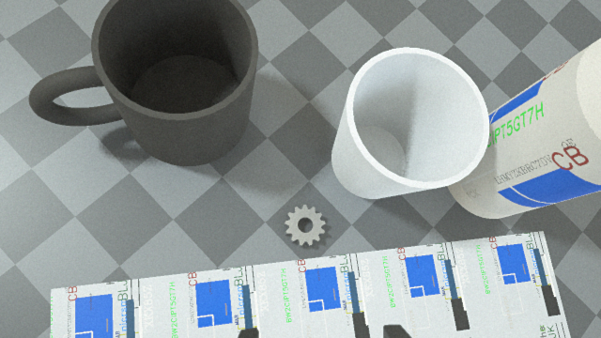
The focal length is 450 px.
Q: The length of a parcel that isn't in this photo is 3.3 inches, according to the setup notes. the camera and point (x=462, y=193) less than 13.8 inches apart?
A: Yep.
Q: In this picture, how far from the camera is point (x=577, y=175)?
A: 7.9 inches.
